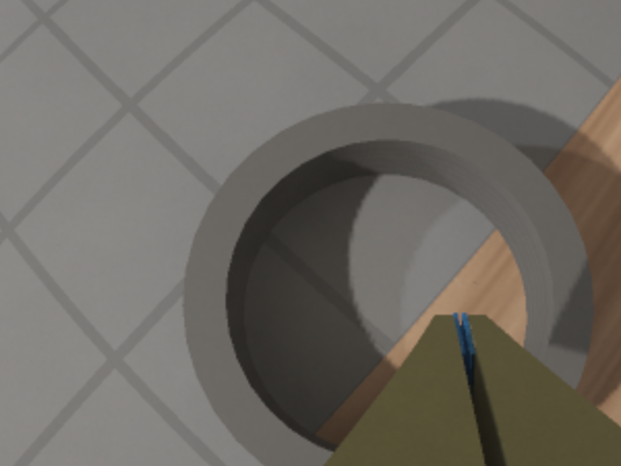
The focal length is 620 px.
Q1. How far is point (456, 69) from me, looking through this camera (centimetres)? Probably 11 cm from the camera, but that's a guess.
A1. about 18 cm

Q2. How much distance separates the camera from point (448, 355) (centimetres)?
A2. about 9 cm

